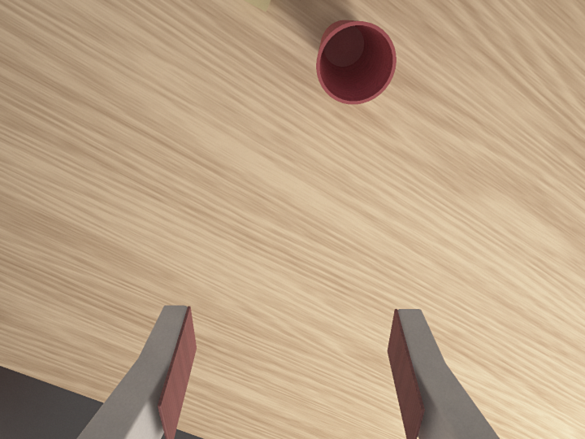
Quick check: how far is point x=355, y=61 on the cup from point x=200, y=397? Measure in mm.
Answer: 589 mm.
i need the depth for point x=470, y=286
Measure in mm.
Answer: 628 mm.
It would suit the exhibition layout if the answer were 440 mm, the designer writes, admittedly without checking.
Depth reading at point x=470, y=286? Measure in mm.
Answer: 628 mm.
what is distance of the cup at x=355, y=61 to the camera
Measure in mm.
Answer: 464 mm.
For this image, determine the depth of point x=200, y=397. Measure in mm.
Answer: 745 mm.
